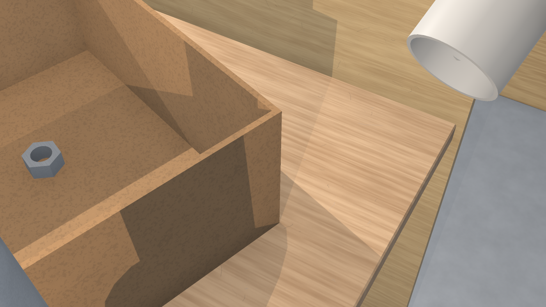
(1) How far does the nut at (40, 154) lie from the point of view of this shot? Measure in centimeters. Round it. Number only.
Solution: 76
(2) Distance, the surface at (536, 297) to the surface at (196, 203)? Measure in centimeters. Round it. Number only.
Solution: 118
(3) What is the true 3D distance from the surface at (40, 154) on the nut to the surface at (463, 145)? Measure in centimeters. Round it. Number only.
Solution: 133
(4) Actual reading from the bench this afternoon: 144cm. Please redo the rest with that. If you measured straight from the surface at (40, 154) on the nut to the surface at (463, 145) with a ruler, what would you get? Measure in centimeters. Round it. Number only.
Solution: 144
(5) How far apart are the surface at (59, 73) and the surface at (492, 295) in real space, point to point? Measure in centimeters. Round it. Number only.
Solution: 120
